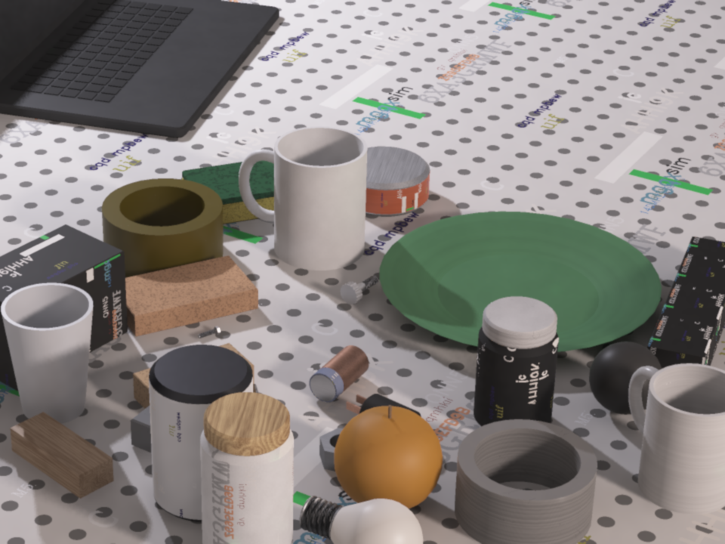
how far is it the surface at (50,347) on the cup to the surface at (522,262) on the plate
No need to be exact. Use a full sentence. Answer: The 3D distance between the surface at (50,347) on the cup and the surface at (522,262) on the plate comes to 0.5 m.
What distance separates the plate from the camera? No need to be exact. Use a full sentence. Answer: Measured from the camera, the plate is 1.7 m away.
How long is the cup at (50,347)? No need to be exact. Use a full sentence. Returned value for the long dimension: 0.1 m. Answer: The true length of the cup at (50,347), not its pixel size, is 0.1 m.
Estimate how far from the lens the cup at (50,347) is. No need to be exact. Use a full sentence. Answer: The scene depth at the cup at (50,347) is 1.4 m.
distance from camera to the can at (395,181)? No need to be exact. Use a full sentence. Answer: The camera sees the can at (395,181) at a depth of 1.7 m.
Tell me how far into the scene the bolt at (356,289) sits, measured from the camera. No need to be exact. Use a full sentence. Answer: The scene depth at the bolt at (356,289) is 1.6 m.
